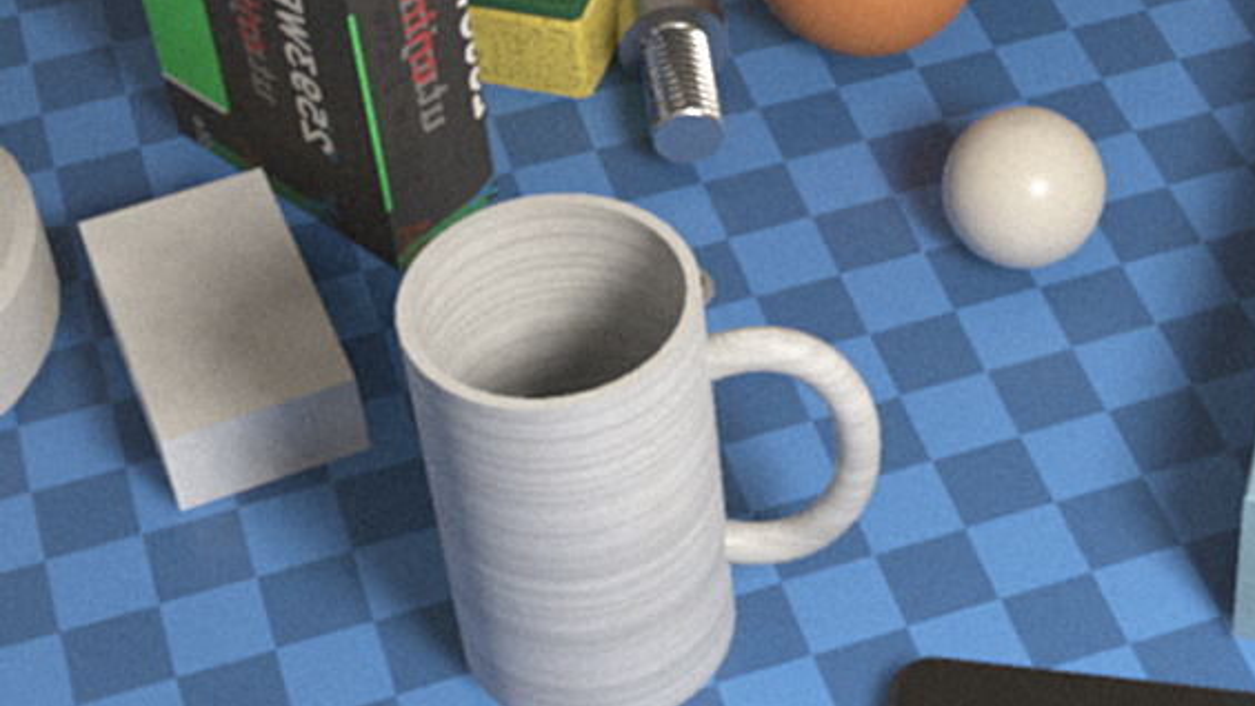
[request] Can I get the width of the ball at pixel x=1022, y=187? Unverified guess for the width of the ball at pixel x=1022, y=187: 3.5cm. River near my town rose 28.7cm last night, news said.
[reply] It's about 4.1cm across.
